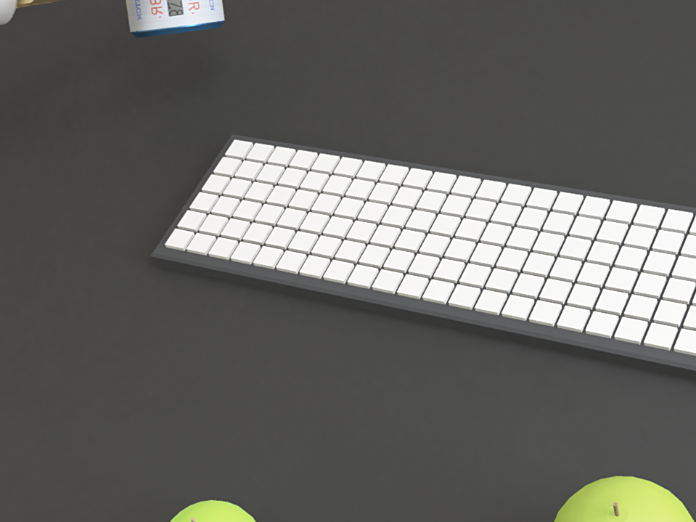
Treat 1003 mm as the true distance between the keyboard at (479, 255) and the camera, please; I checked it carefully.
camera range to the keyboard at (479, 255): 1003 mm
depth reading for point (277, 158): 1117 mm
